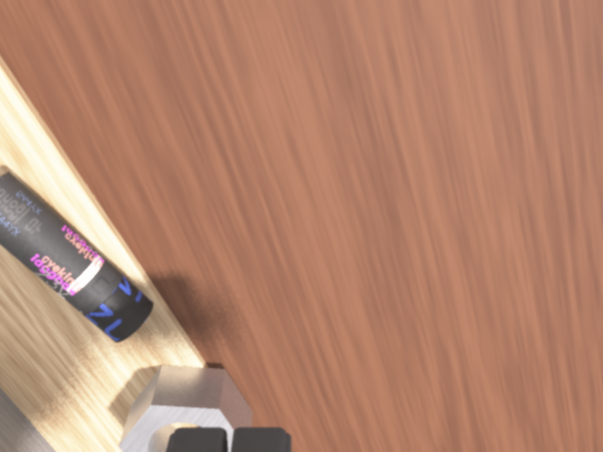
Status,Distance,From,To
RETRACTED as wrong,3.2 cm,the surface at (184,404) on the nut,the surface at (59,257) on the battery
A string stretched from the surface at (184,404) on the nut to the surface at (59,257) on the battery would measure 5.2 cm.
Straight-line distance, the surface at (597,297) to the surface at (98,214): 14.2 cm.
